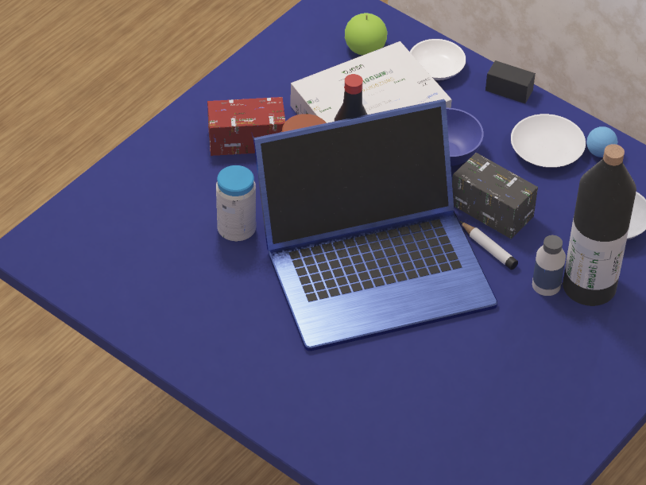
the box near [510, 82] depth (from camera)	3.43 m
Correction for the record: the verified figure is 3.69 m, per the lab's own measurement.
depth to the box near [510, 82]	3.69 m
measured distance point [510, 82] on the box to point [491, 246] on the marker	0.4 m
